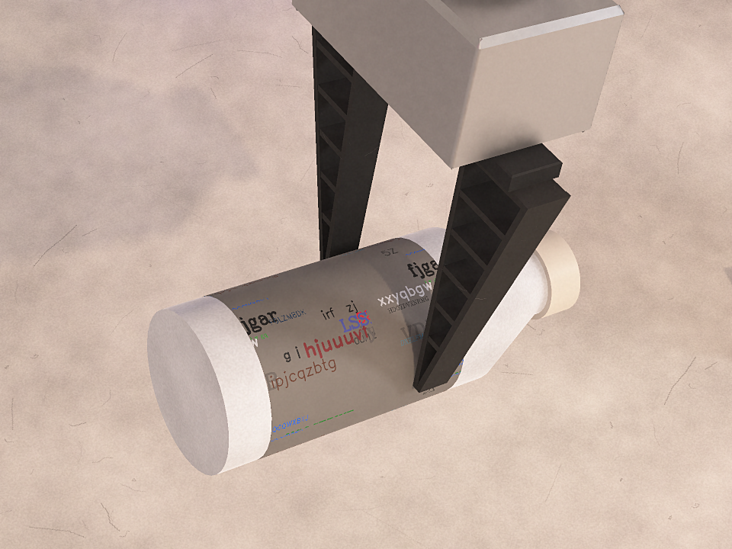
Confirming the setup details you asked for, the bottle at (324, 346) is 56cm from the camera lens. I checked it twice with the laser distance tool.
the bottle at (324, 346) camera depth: 56cm
